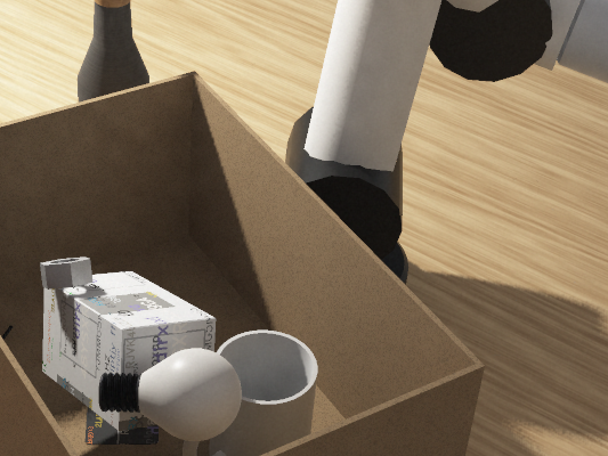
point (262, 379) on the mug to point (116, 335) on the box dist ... 16.3 centimeters
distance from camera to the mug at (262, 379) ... 102.9 centimeters
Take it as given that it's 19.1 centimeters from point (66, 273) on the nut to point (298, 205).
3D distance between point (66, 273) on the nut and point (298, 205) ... 19.1 centimeters
